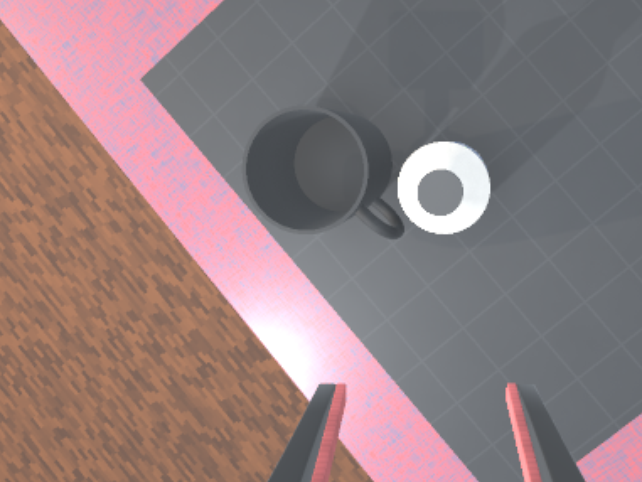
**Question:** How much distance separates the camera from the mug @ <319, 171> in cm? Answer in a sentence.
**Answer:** The mug @ <319, 171> has a depth from the camera of 52.4 centimetres.

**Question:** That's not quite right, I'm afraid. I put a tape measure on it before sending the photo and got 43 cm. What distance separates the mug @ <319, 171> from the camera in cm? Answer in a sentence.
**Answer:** The camera is separated from the mug @ <319, 171> by 43 centimetres.

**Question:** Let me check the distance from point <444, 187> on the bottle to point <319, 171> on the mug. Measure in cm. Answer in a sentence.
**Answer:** Measured in 3D, the distance from point <444, 187> on the bottle to point <319, 171> on the mug is 14.5 centimetres.

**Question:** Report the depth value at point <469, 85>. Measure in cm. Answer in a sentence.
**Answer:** The range from the camera to point <469, 85> is 39.3 centimetres.

